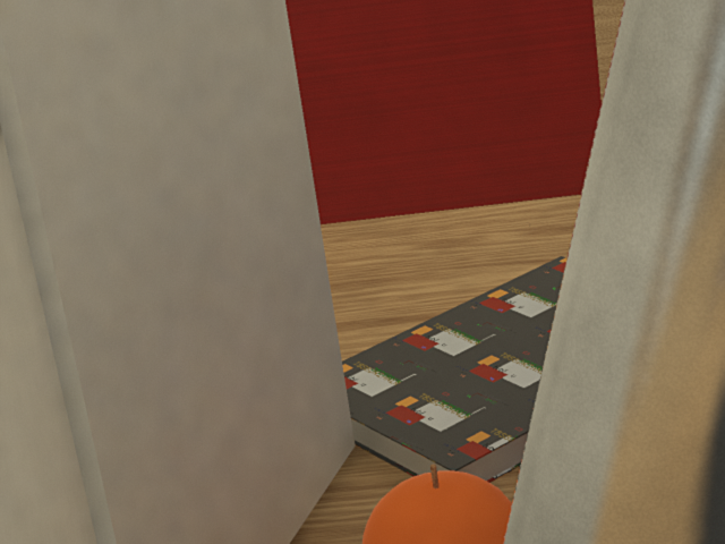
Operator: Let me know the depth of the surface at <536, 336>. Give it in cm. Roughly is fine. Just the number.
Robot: 97
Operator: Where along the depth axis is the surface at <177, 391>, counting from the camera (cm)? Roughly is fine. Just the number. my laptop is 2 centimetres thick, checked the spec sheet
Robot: 74
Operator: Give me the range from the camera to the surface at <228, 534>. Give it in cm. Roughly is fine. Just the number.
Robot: 79
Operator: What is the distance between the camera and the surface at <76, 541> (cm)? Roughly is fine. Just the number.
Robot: 65
